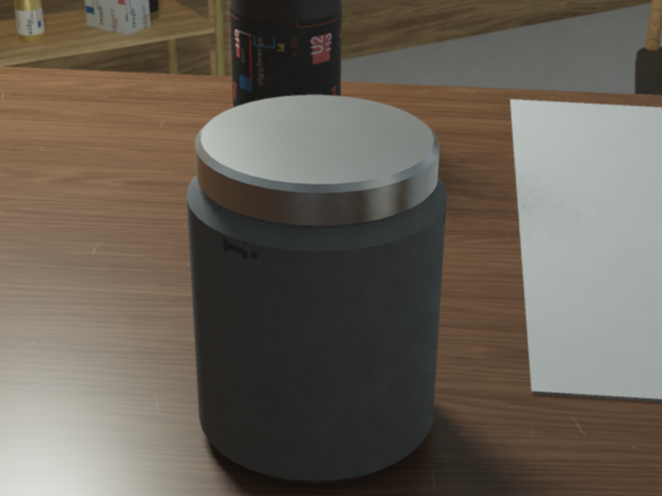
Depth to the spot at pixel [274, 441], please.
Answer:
40.3 centimeters
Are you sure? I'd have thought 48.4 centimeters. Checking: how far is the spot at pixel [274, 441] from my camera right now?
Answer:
40.3 centimeters
